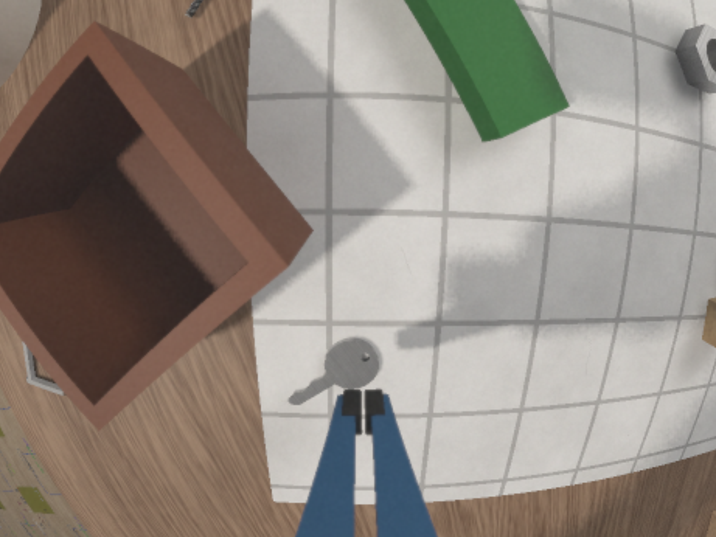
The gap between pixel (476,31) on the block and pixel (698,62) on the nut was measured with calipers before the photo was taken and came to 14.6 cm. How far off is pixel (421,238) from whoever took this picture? 20 cm.
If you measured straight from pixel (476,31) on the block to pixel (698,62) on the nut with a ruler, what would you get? 14.6 cm.
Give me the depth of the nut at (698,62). 16.1 cm.
